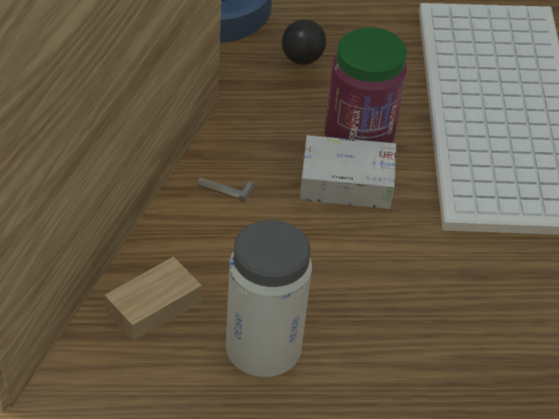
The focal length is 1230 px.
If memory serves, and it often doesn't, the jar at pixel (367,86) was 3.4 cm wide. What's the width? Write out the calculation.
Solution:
Depth ≈ 106.0 cm
Edges: (330, 79), (403, 88)
Span in the image = √((403 − 330)² + (88 − 79)²) = 74 px
Actual span = depth × span in the image / focal length = 106.0 × 74 / 1230 = 6.4 cm
